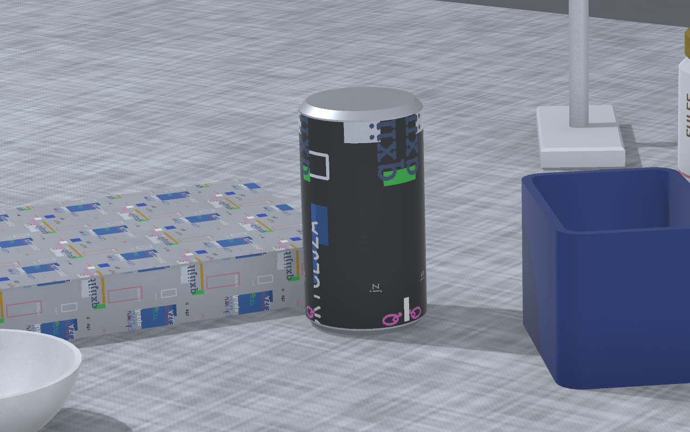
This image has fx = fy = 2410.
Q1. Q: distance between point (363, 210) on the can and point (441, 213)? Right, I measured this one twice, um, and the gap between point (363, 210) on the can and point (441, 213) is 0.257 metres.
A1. 0.257 metres.

